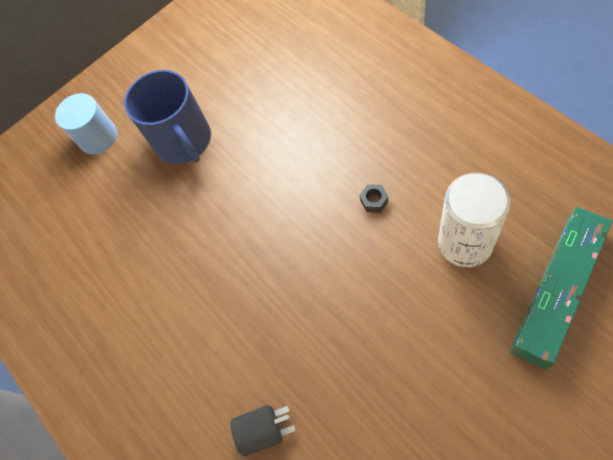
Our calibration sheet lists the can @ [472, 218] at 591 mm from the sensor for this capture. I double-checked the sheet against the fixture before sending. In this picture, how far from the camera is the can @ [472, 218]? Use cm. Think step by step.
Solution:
Distance ≈ 59.1 cm (from the question)
No estimate is needed, so the answer is 59.1 cm.
